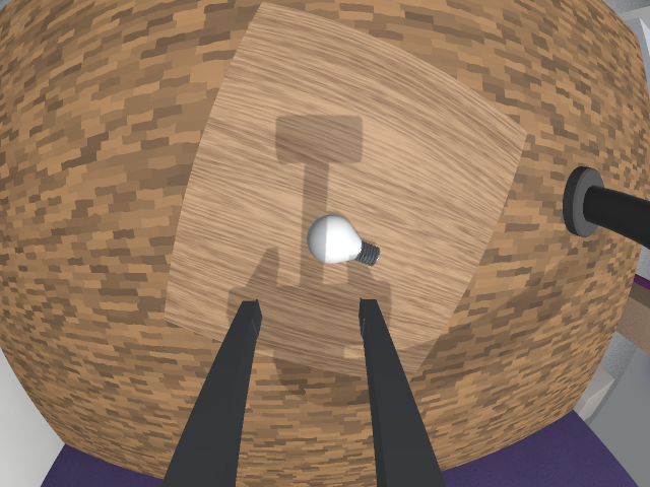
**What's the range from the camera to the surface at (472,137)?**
It's 21.2cm away.

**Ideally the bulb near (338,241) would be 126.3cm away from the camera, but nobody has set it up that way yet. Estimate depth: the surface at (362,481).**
Looks like 36.5cm.

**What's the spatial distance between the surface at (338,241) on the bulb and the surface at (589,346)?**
Straight line: 58.1cm.

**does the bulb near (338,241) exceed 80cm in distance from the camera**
Nope.

